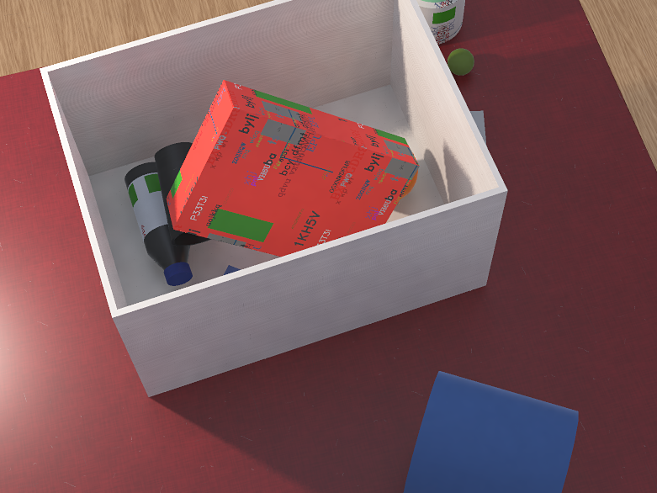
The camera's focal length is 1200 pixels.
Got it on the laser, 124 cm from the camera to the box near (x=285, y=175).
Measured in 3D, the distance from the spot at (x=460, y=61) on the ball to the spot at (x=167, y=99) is 37 cm.
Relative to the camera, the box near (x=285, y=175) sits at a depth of 124 cm.
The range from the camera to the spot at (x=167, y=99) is 136 cm.
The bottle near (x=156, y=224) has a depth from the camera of 135 cm.
